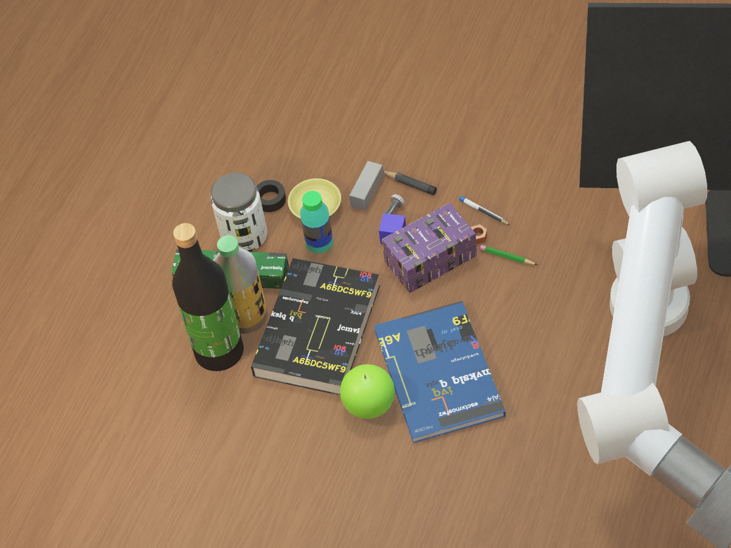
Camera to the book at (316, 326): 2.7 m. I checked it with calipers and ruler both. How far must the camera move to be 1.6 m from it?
That would be 1.1 m.

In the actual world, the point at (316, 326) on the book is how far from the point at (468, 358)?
The 3D distance between the point at (316, 326) on the book and the point at (468, 358) comes to 0.3 m.

